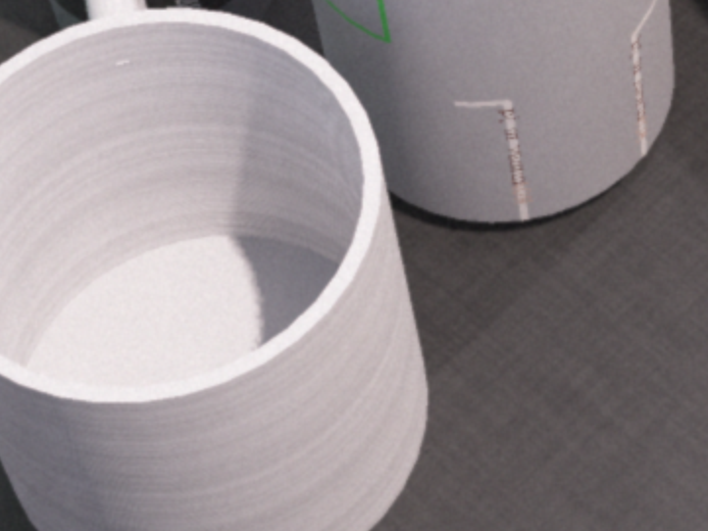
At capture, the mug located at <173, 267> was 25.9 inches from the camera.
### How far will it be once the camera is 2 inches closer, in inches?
That would be 23.9 inches.

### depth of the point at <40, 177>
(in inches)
In camera coordinates, the point at <40, 177> has a depth of 24.5 inches.

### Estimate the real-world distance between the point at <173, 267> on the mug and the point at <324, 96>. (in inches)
The Euclidean distance from the point at <173, 267> on the mug to the point at <324, 96> measures 3.1 inches.

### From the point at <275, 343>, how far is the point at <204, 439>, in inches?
In the real scene, the point at <275, 343> and the point at <204, 439> are separated by 1 inch, point to point.

